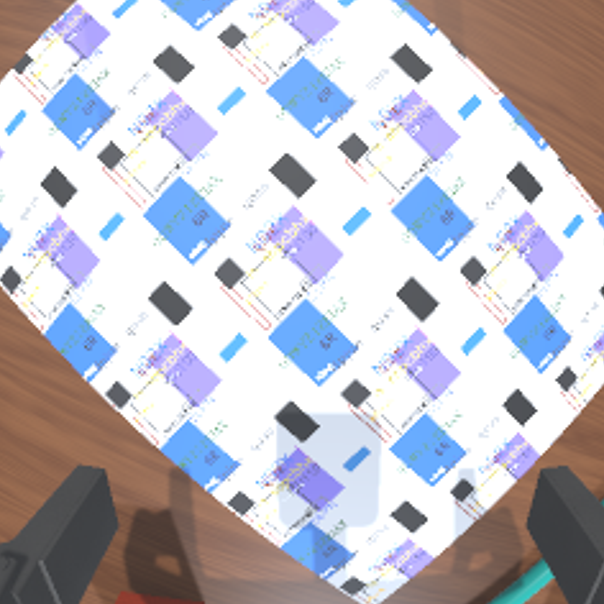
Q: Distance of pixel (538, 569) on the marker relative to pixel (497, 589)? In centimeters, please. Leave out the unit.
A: 2.5
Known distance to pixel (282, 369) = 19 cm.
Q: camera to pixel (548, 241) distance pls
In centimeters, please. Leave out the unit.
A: 18.8
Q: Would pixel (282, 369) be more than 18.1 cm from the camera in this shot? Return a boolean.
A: true
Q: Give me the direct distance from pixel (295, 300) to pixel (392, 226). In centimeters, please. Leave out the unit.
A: 4.8
